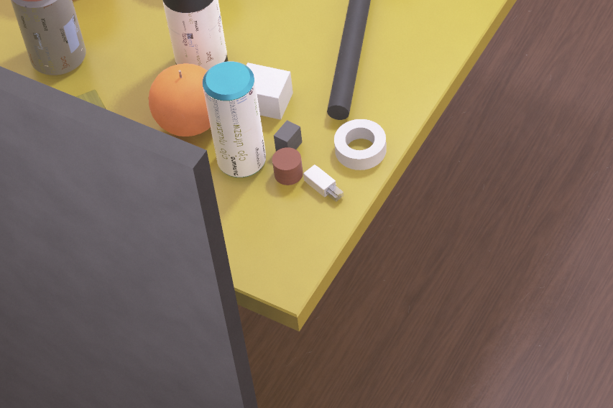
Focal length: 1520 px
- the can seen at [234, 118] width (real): 0.05 m
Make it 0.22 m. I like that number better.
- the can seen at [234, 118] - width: 0.05 m
